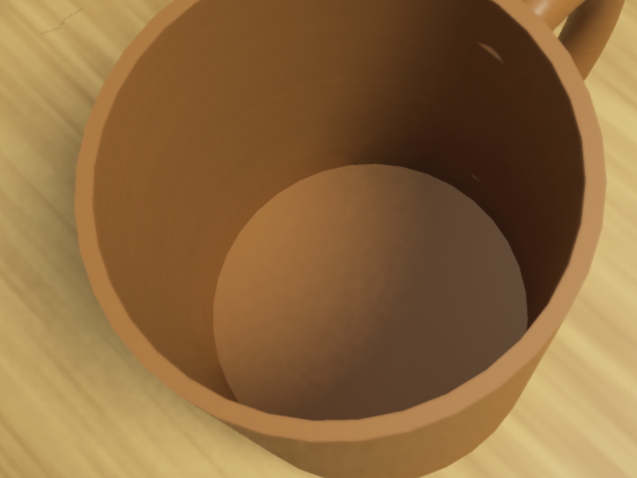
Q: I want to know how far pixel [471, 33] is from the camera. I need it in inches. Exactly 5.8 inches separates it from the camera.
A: 5.8 inches
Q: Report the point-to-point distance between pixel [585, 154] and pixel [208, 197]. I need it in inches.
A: roughly 3.1 inches
